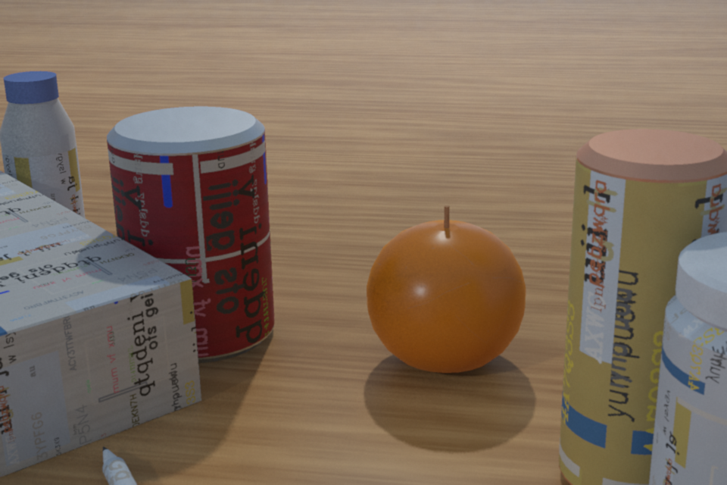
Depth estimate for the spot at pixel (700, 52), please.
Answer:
about 1196 mm
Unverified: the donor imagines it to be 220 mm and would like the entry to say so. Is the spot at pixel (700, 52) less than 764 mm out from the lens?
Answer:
no
